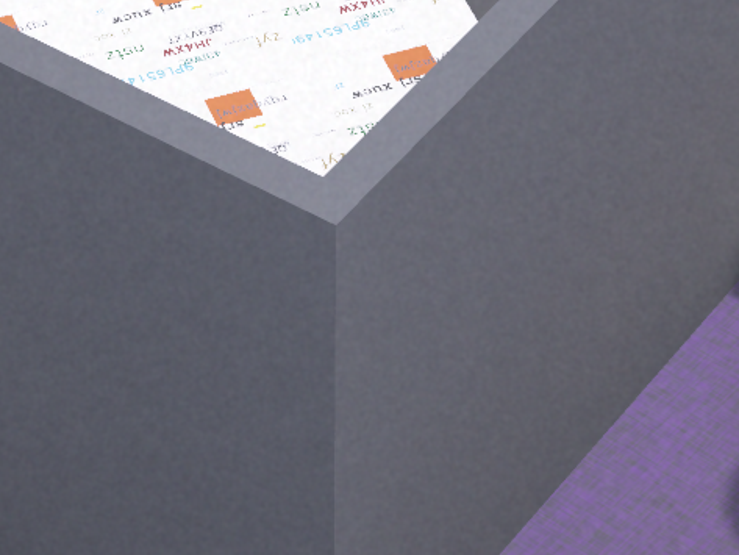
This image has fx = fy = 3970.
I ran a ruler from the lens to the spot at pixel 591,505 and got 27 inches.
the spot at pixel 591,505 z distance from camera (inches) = 27
